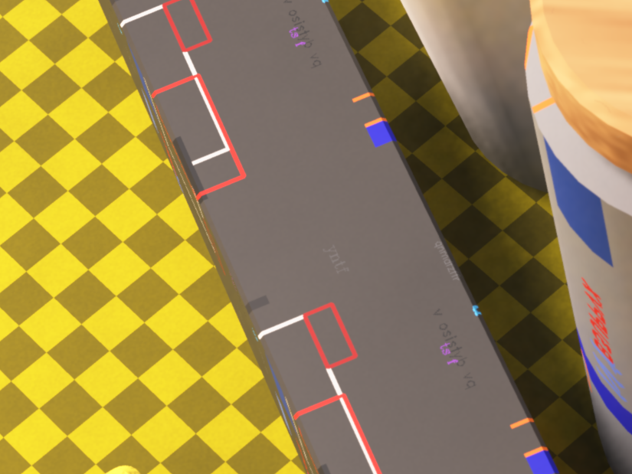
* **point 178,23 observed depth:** 68.1 cm
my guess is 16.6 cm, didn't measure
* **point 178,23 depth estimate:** 68.1 cm
